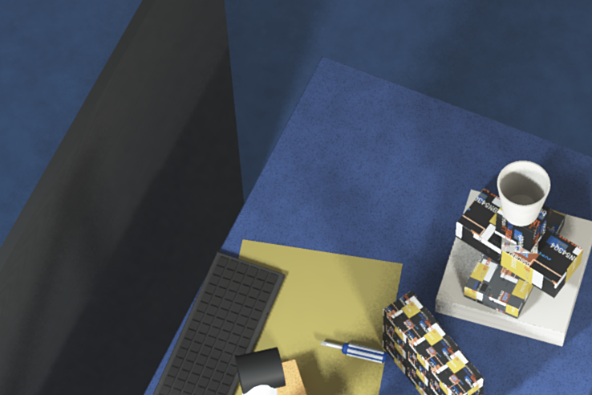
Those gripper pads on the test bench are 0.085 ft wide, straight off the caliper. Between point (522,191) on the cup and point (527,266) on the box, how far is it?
0.5 ft
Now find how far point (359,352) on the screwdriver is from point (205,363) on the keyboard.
0.9 ft
